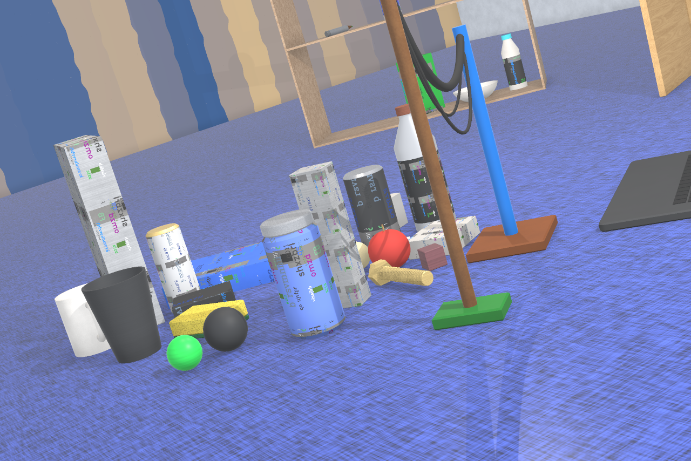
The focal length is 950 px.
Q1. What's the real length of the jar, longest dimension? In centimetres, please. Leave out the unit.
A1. 15.7

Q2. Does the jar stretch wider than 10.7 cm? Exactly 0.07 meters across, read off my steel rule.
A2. no

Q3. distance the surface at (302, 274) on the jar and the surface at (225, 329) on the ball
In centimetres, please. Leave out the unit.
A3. 12.8

